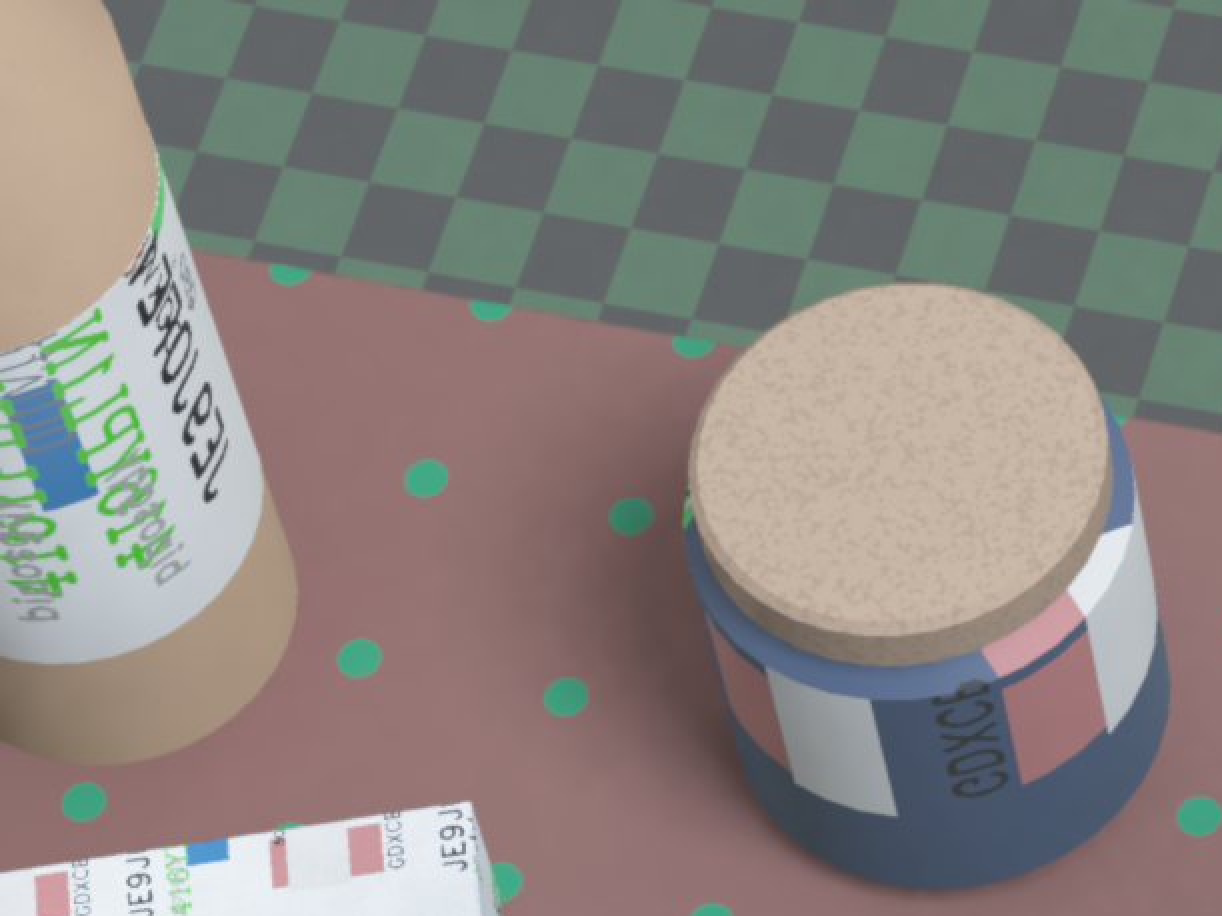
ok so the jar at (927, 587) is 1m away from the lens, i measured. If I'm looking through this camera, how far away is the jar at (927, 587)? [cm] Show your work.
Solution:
Distance ≈ 100.0 cm (as stated)
No estimate is needed, so the answer is 100.0 cm.
